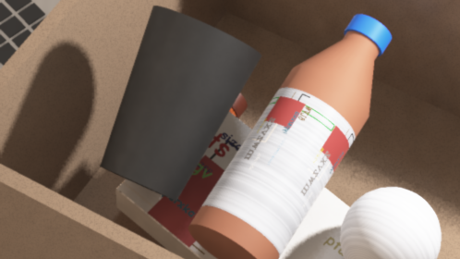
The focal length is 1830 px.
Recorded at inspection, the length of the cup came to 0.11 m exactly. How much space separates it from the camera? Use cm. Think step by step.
Real span = 11.0 cm (your figure)
Edge pixels: (138, 183), (209, 25)
Apparent span = sqrt((209 - 138)^2 + (183 - 25)^2) = 173 px
Distance = focal length * real span / apparent span = 1830 * 11.0 / 173 = 116.4 cm
